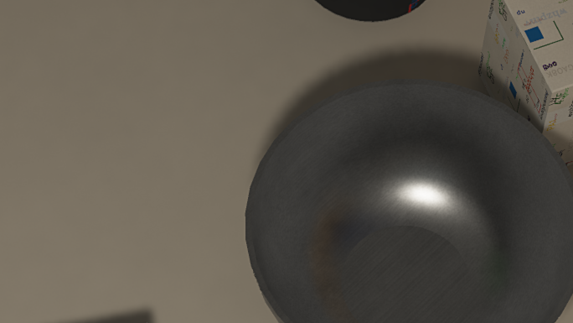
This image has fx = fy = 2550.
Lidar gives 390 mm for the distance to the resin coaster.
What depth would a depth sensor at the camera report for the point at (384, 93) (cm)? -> 119.2 cm.
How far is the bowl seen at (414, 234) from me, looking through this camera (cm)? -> 121.8 cm.
